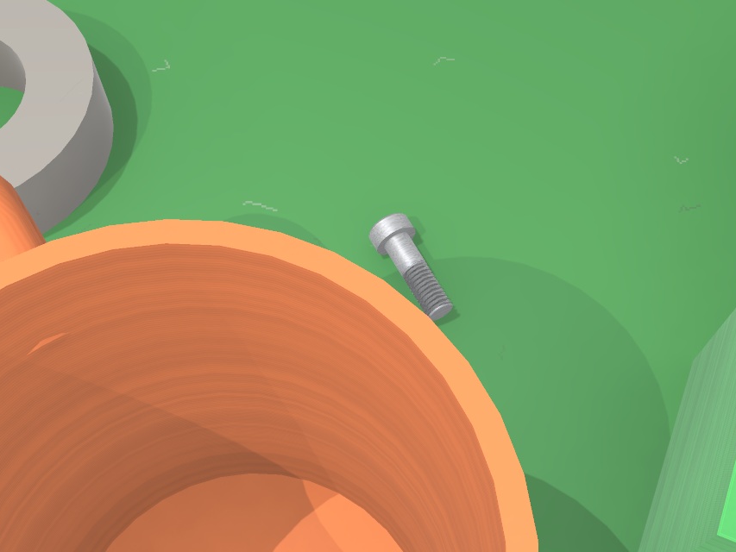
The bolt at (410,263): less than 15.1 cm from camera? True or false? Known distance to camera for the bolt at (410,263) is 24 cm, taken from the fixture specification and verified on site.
false
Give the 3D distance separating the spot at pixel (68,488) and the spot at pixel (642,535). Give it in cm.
12.6
